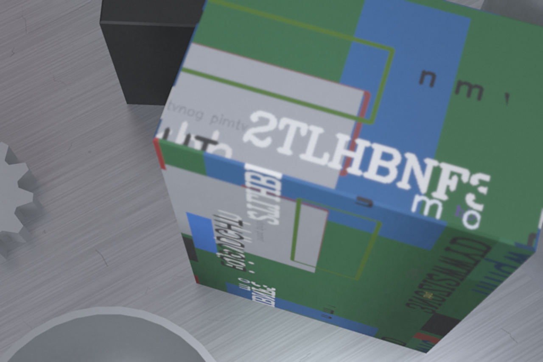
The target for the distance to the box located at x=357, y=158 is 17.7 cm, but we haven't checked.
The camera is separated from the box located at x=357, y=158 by 23.2 cm.
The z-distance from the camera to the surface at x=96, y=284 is 38.7 cm.
